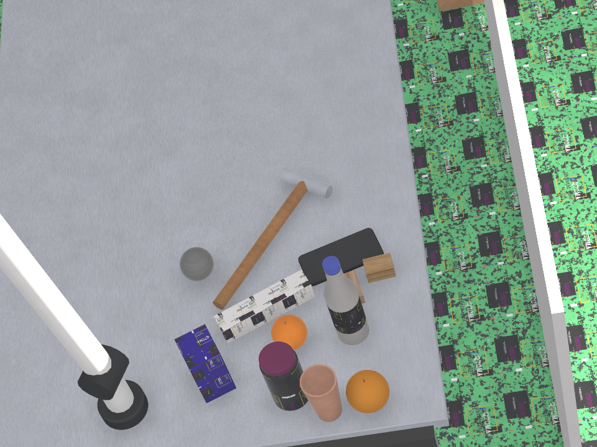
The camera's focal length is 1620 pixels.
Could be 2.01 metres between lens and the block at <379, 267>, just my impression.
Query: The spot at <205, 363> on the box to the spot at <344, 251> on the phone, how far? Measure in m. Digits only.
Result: 0.39
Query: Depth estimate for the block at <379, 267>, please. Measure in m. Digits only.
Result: 3.03
